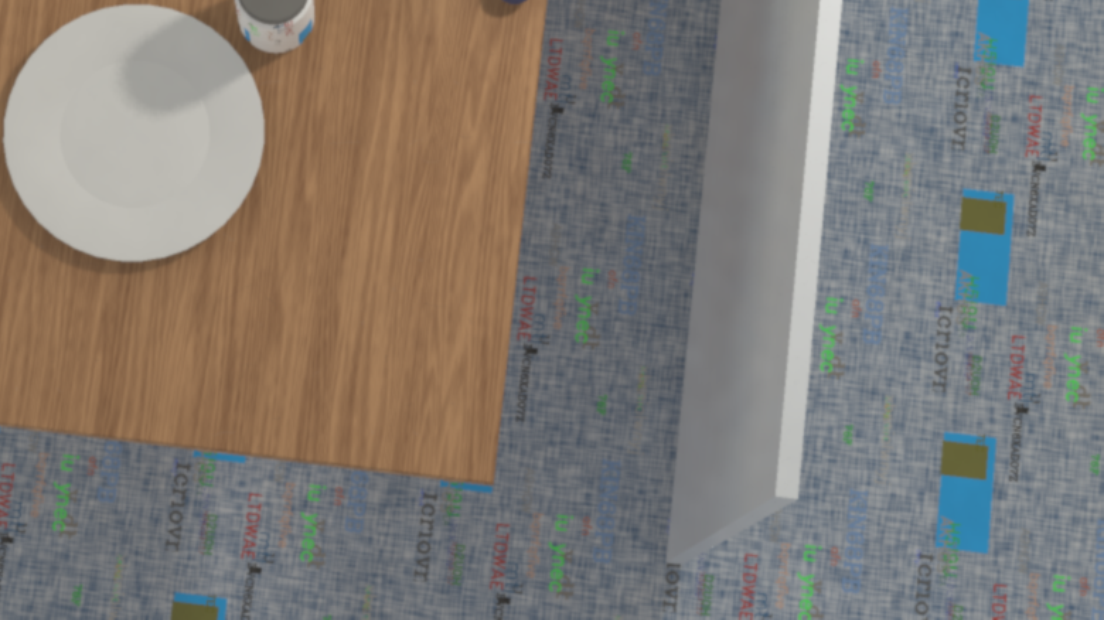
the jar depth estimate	323 centimetres
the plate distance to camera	333 centimetres
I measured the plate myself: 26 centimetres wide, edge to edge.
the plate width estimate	26 centimetres
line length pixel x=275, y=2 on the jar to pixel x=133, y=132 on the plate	23 centimetres
